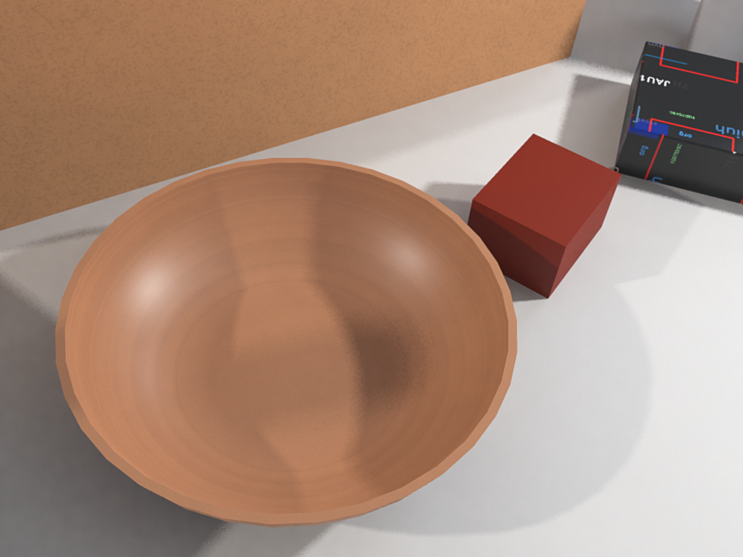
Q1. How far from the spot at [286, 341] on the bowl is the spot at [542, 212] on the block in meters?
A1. I get 0.112 meters.

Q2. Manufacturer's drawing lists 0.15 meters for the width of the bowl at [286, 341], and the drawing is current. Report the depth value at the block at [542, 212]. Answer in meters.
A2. 0.337 meters from the camera.

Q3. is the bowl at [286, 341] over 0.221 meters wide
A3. No

